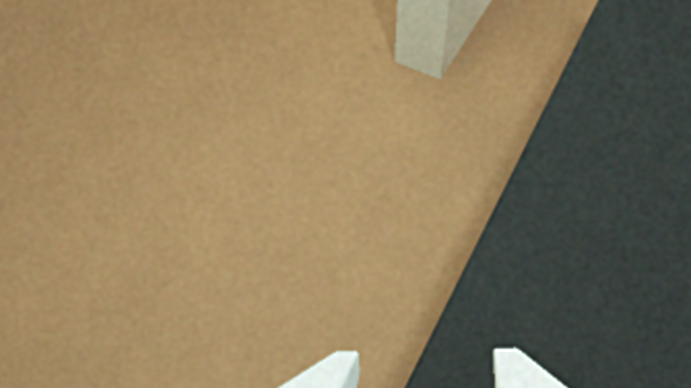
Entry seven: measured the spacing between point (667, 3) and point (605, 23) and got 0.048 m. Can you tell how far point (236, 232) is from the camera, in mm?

1281

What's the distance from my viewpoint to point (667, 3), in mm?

464

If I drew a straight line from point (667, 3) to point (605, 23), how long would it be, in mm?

48

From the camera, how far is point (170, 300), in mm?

1215

